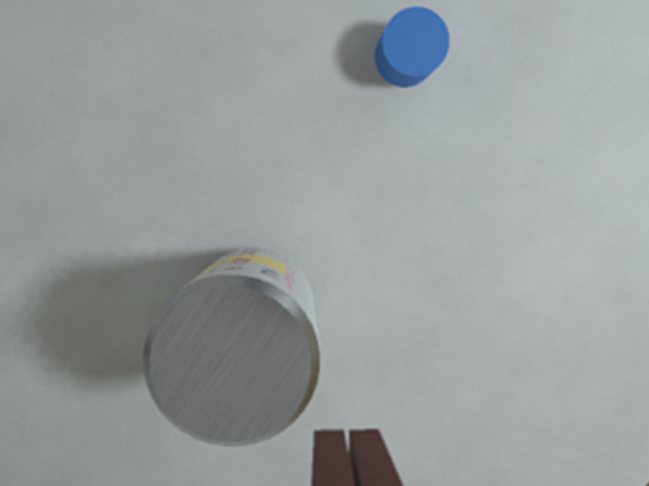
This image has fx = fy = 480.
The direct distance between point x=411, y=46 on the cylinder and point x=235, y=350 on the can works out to 7in.
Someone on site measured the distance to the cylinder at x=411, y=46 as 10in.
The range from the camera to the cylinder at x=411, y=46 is 10in.
